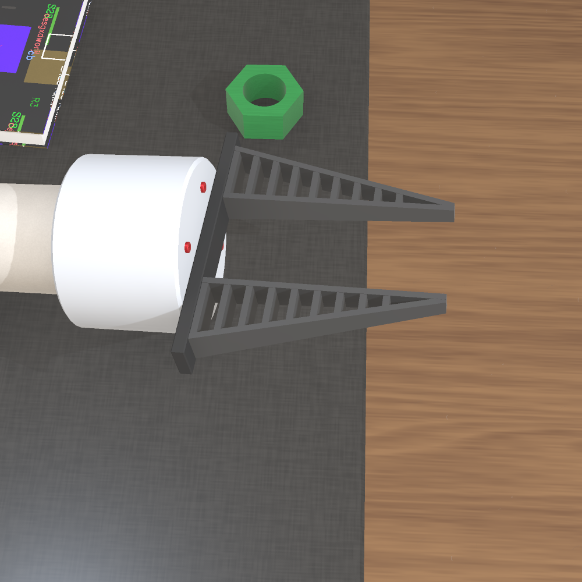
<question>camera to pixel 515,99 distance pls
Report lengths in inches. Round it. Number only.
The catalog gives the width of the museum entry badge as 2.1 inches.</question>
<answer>59</answer>
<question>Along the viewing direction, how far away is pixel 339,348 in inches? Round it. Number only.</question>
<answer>22</answer>
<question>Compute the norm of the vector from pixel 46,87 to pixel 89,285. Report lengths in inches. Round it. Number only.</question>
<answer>8</answer>
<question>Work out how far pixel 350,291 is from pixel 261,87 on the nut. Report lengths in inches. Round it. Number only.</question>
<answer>8</answer>
